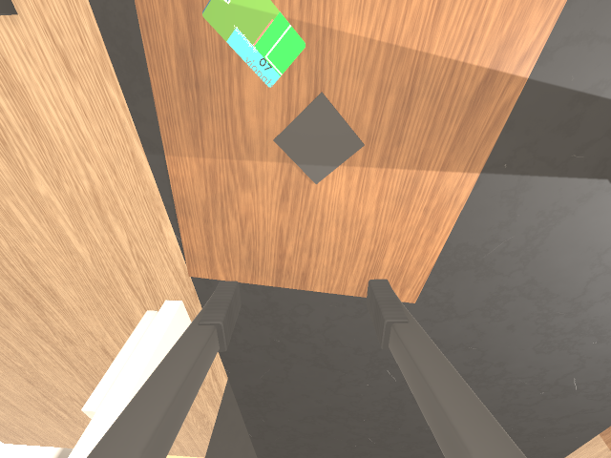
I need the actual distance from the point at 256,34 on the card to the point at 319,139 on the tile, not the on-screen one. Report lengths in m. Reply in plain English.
That's roughly 0.116 m.
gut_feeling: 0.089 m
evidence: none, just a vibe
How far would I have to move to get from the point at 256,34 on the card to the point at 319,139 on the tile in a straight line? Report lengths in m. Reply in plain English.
The distance is about 0.116 m.
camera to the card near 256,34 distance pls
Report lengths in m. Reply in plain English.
About 0.259 m.
